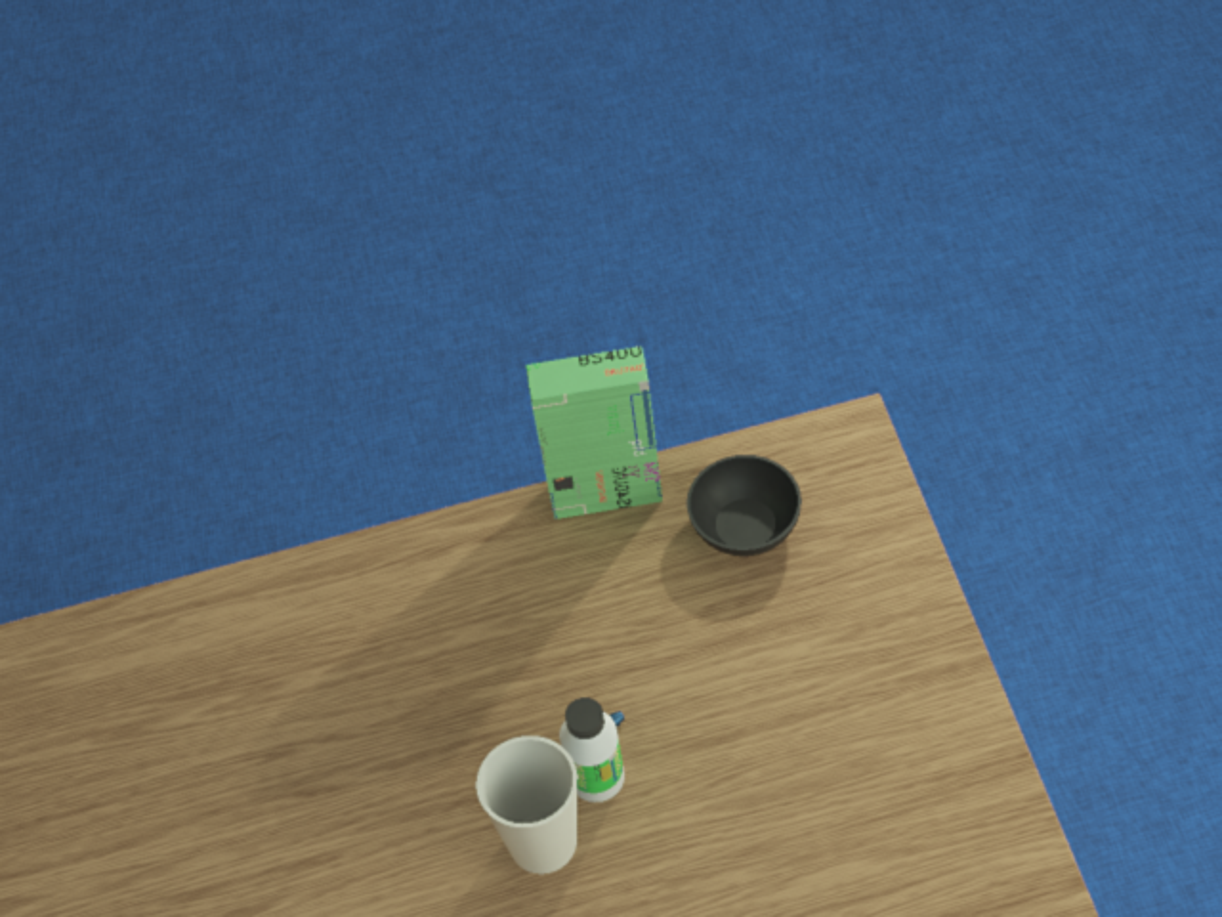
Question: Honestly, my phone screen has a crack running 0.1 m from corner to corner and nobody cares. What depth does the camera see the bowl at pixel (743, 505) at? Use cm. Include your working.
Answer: Real span ~ 9.6 cm
Opposite edges: (688, 505), (800, 505)
Span in the image = 800 - 688 = 112 px
Focal length ~ 2200 px
Distance from the camera = focal length * real span / span in the image = 2200 * 9.6 / 112 = 188.6 cm
